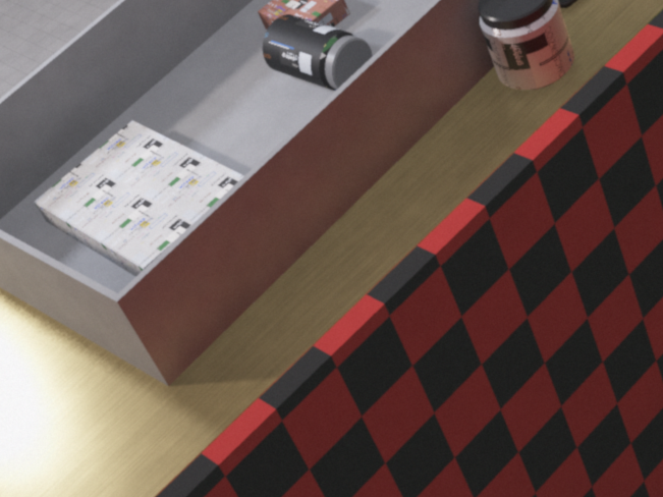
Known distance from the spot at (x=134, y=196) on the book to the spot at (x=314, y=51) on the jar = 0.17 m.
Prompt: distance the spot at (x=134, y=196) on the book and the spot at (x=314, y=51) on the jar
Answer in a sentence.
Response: It comes to 0.17 m.

